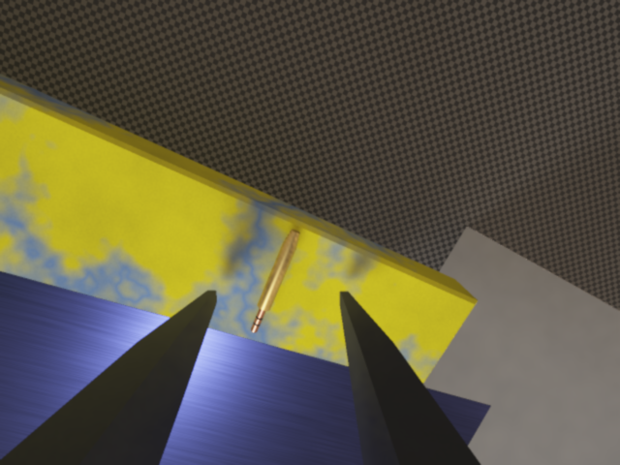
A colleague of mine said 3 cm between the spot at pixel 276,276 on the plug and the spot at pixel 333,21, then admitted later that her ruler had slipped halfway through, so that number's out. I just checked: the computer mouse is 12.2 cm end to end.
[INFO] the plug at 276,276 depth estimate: 15.2 cm
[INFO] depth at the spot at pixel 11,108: 13.6 cm
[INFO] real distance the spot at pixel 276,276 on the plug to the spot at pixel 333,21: 69.5 cm
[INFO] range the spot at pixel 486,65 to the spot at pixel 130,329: 81.7 cm
